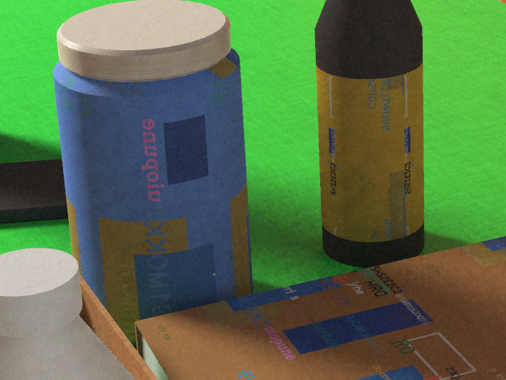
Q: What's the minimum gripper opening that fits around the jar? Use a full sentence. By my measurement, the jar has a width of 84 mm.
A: The width across the jar works out to 84 mm.
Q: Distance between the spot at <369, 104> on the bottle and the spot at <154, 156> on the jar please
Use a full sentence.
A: Between the spot at <369, 104> on the bottle and the spot at <154, 156> on the jar, the distance is 126 mm.
